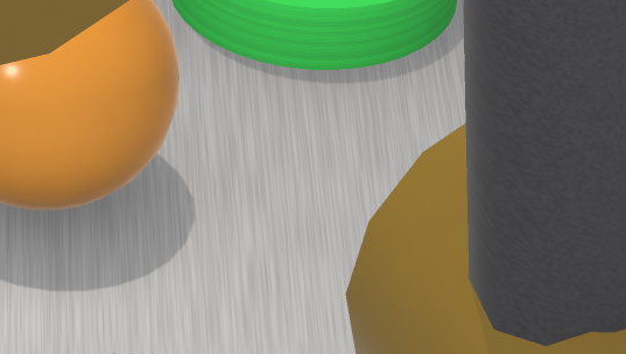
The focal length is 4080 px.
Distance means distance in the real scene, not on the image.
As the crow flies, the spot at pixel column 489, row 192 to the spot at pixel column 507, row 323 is 4 cm.
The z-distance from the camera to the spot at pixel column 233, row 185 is 128 cm.
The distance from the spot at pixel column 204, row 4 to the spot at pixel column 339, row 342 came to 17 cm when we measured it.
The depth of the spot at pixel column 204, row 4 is 135 cm.
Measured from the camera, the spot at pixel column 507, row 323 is 96 cm away.
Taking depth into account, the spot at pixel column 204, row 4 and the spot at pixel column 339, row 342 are 17 cm apart.
